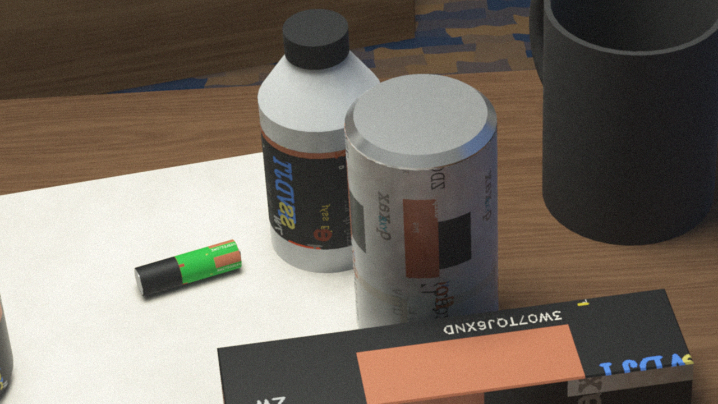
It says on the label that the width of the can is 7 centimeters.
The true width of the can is 7 centimeters.
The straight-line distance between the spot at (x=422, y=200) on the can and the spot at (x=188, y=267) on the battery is 17 centimeters.
